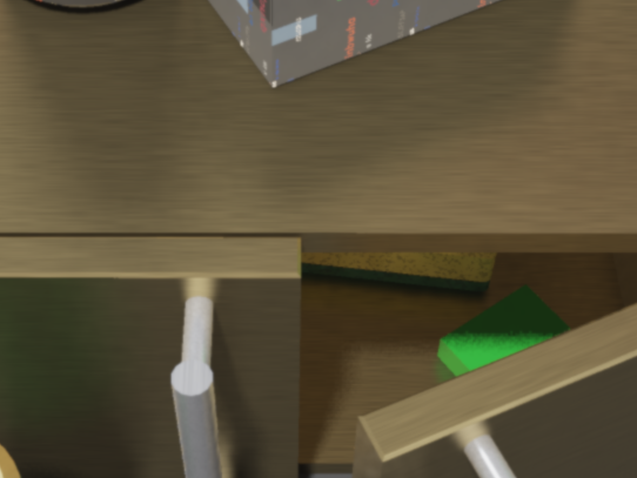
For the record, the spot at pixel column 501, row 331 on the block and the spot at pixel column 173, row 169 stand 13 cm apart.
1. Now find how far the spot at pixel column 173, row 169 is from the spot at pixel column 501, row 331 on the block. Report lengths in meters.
0.13 meters
